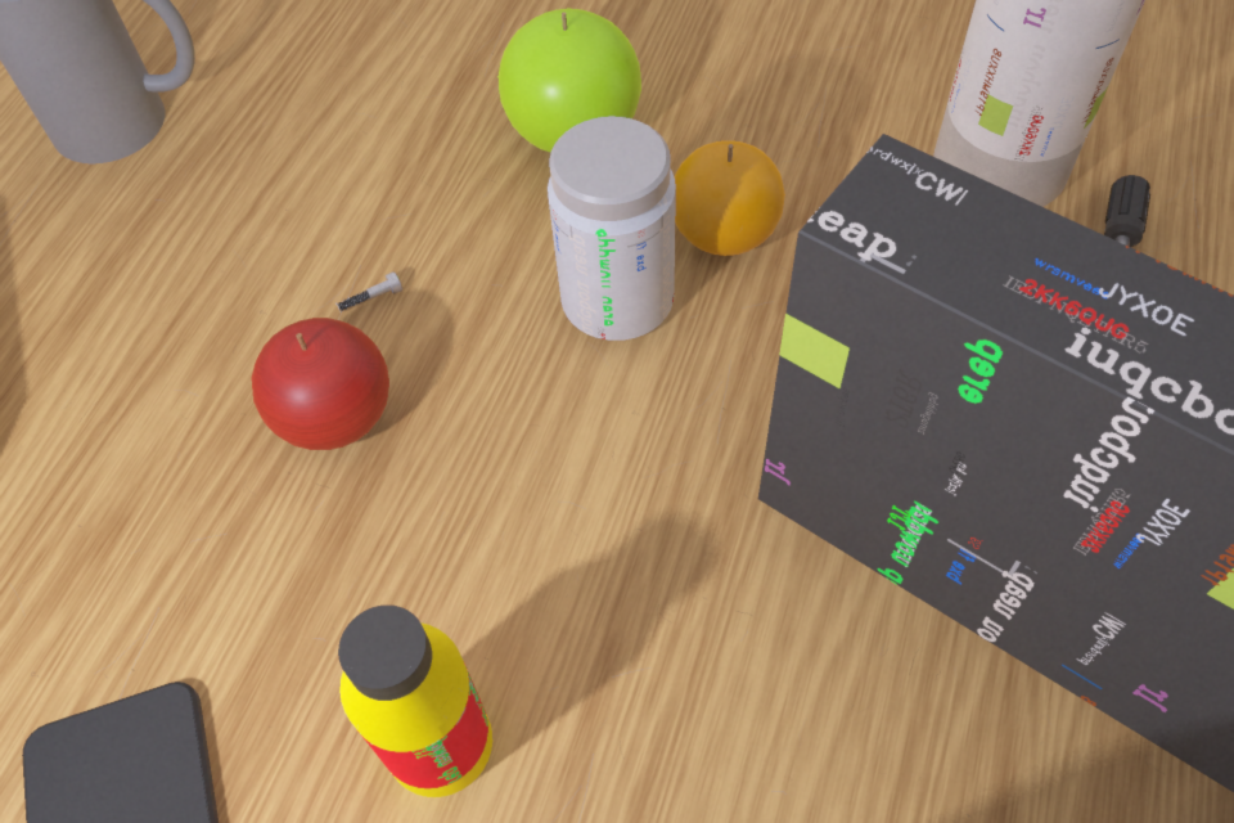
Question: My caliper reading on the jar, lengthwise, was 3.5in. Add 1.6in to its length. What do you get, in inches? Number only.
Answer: 5.1

